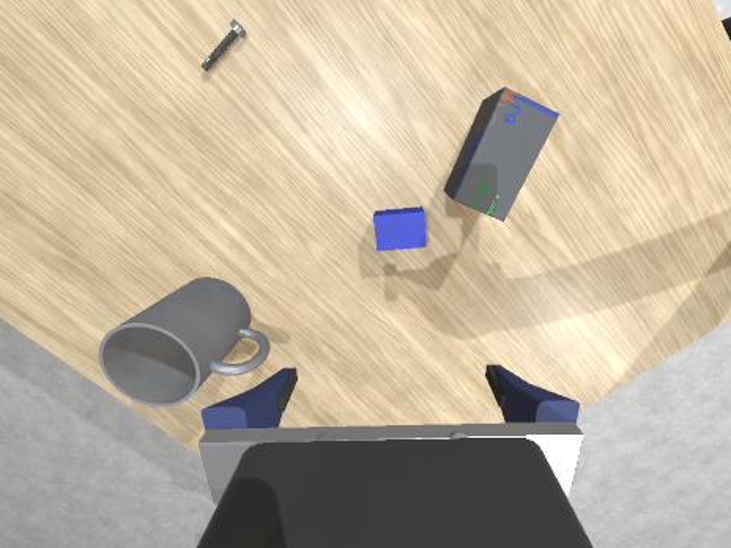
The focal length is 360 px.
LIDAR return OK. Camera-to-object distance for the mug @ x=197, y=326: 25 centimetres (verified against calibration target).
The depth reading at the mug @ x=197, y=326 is 25 centimetres.
